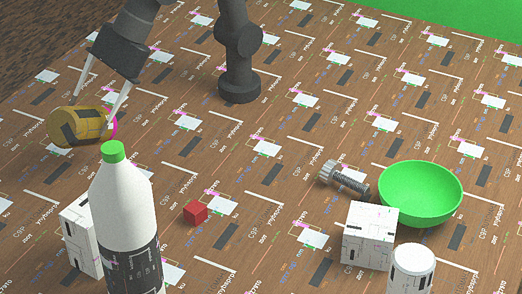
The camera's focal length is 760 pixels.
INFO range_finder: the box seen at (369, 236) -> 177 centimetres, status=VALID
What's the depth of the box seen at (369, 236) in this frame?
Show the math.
Distance = 177.0 cm (given)
Answer: 177.0 cm
